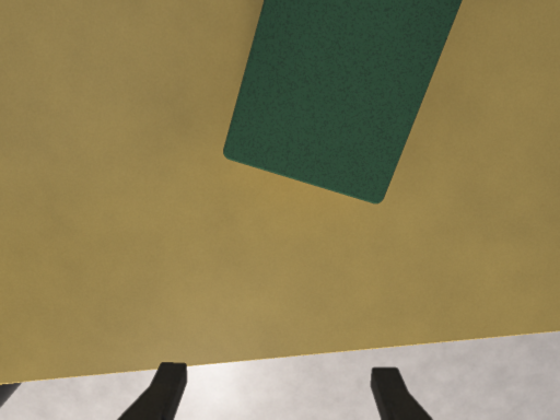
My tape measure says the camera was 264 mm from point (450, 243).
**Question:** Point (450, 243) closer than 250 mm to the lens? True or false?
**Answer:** false

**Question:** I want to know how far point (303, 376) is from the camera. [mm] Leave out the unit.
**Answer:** 1151

